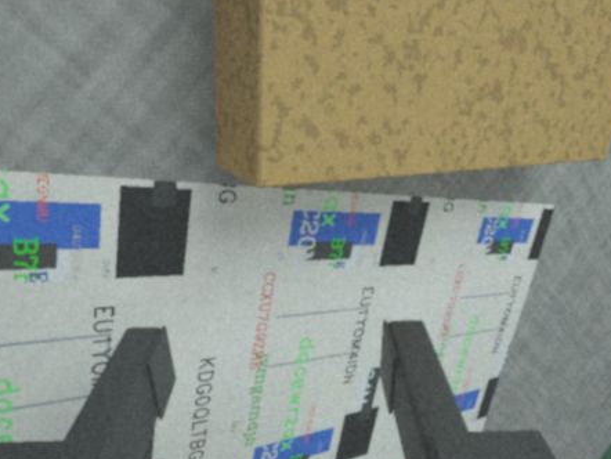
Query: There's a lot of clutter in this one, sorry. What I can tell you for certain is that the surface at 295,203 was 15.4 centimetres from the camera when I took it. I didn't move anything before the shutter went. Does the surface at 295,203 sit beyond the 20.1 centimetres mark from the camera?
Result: No.
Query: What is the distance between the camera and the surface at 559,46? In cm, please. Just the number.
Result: 14.7
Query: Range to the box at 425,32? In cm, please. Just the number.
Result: 11.9
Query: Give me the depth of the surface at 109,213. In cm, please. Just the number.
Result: 12.5
